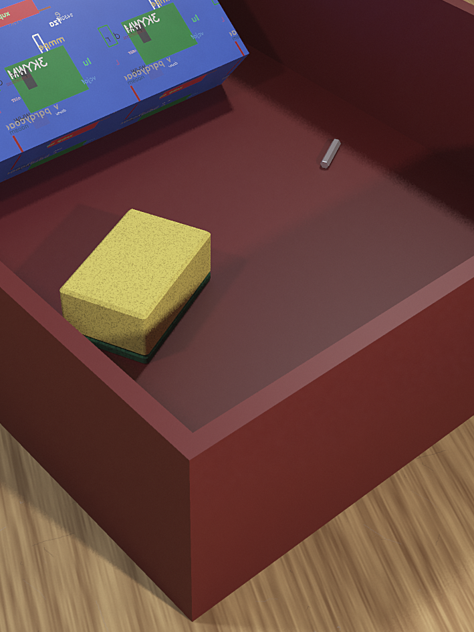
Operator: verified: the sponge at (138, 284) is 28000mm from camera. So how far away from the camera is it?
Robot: About 682mm, going by the photo. Is 28000mm a typo?
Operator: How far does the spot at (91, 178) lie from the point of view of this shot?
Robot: 825mm.
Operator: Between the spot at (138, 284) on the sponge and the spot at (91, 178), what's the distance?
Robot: 170mm.
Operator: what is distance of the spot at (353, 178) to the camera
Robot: 831mm.
